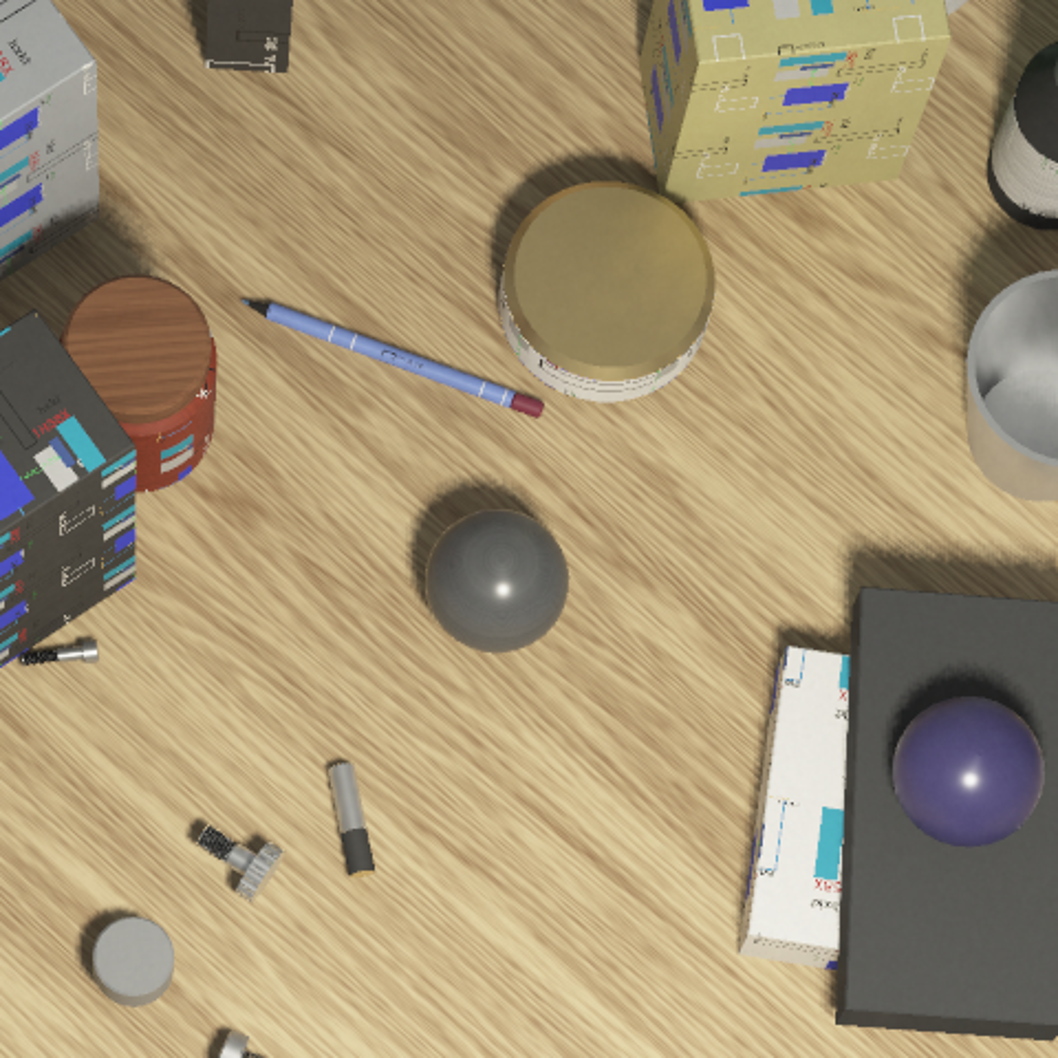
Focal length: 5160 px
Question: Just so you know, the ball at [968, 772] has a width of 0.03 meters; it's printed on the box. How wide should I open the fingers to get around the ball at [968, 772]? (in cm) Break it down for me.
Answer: Actual size = 3.0 cm (given)
So the width is 3.0 cm.
